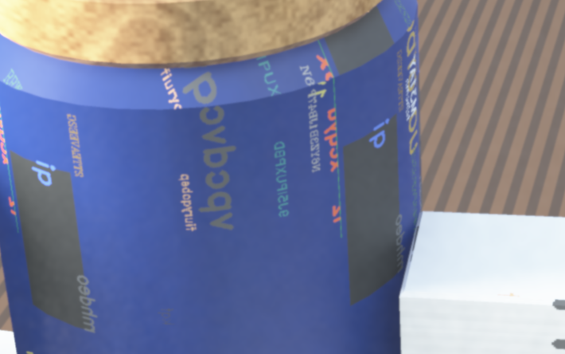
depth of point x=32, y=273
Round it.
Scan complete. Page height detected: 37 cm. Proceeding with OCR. 31 cm
